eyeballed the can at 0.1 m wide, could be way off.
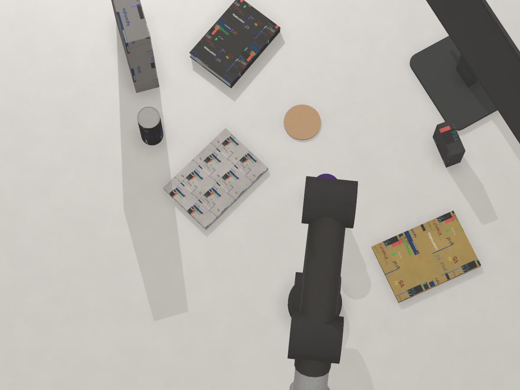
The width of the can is 0.05 m.
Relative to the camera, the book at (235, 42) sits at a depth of 3.52 m.
